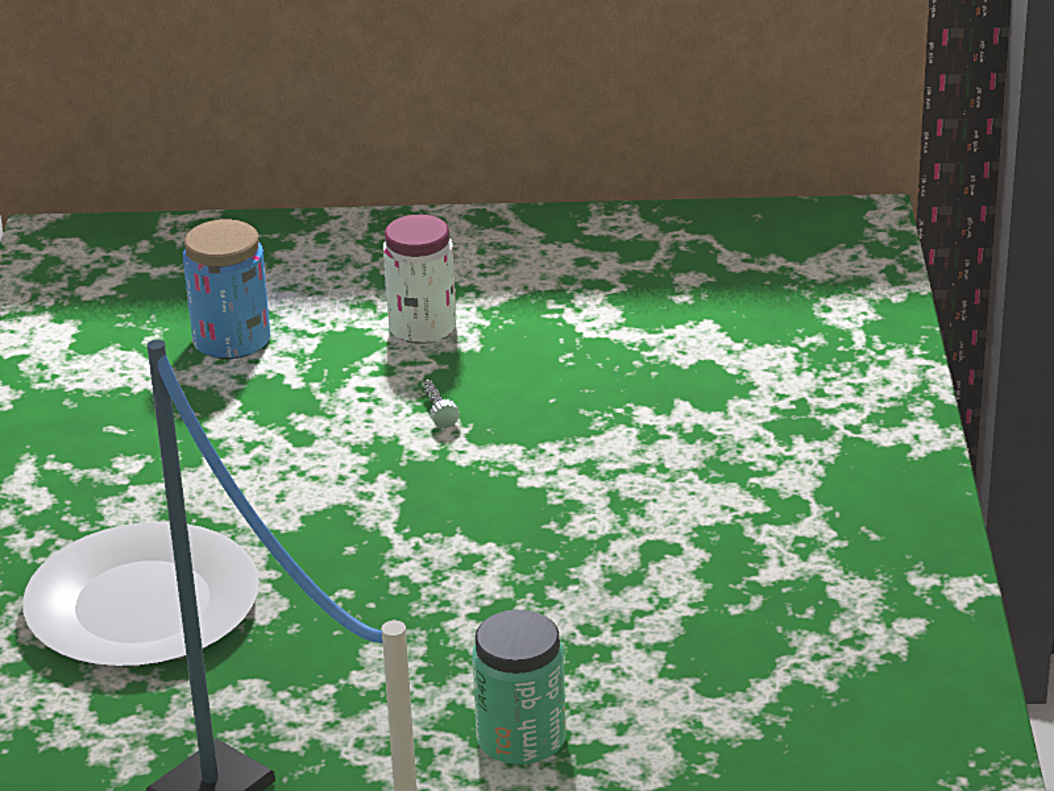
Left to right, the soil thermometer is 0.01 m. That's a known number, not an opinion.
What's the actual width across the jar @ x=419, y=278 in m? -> 0.07 m
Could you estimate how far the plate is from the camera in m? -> 2.54 m
